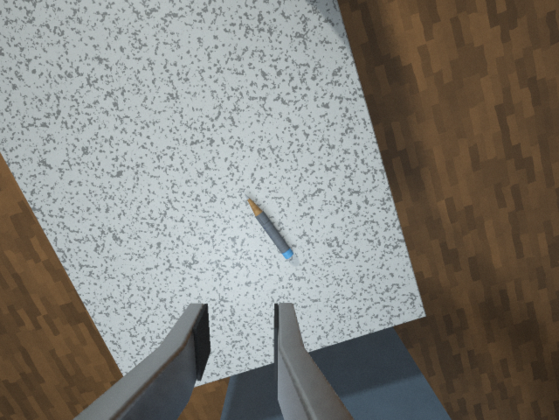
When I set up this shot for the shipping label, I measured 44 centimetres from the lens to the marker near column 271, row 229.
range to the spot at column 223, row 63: 41 centimetres
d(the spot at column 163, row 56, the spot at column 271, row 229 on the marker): 30 centimetres
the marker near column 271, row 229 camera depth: 44 centimetres
